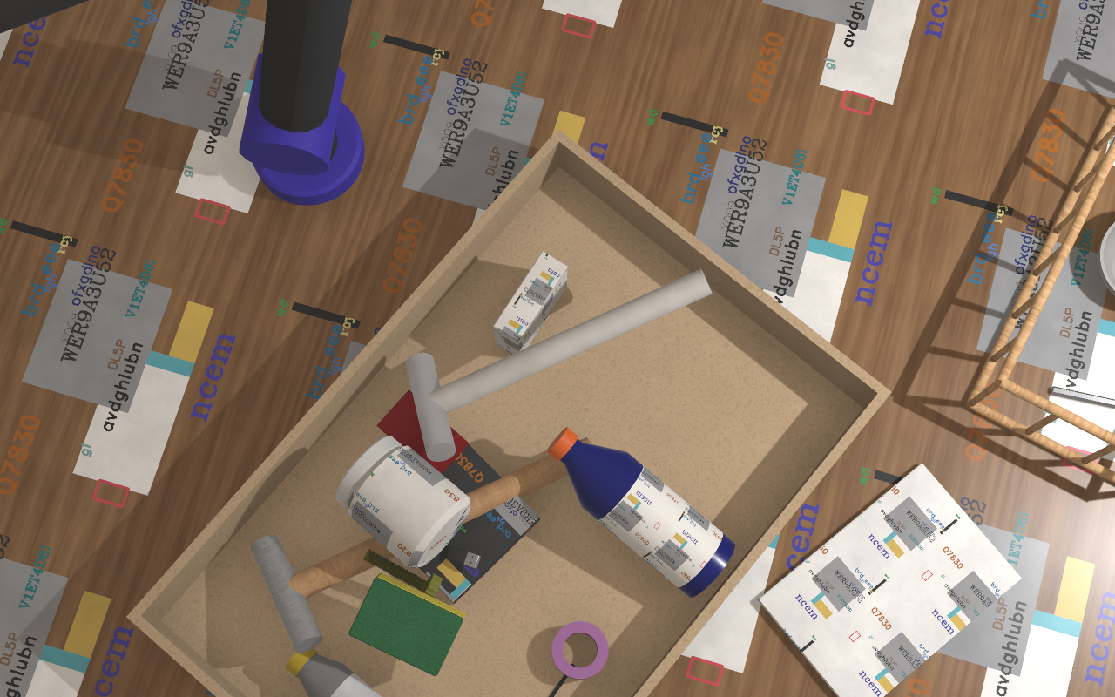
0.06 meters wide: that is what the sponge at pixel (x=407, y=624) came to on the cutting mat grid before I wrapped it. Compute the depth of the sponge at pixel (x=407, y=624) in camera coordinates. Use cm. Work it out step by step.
Real span ≈ 6.0 cm (your figure)
Edges: (392, 655), (422, 593)
Span in the image = √((422 - 392)² + (655 - 593)²) = 69 px
Focal length ≈ 1600 px
Distance from the camera = focal length · real span / span in the image = 1600 · 6.0 / 69 = 139.1 cm
